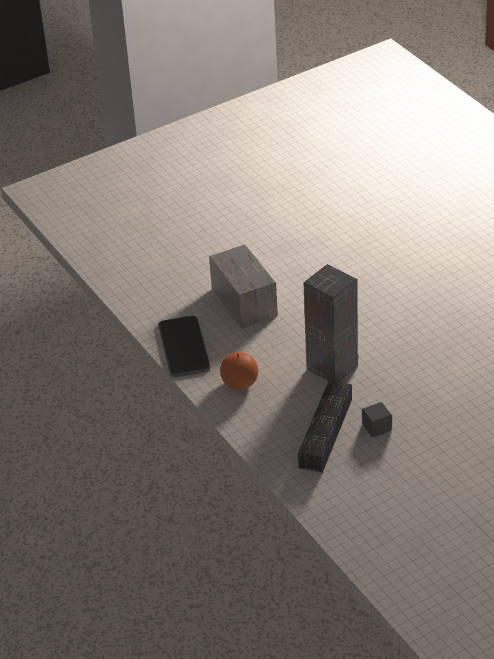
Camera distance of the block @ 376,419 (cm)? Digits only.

290

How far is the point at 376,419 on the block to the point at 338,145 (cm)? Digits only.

87

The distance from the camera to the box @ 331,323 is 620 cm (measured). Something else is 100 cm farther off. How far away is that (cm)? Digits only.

720

